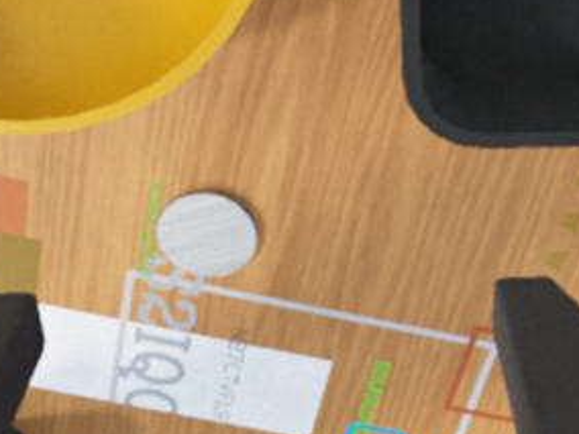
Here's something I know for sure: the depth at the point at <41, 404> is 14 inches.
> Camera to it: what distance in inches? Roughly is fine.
14 inches
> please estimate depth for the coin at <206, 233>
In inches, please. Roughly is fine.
~12 inches
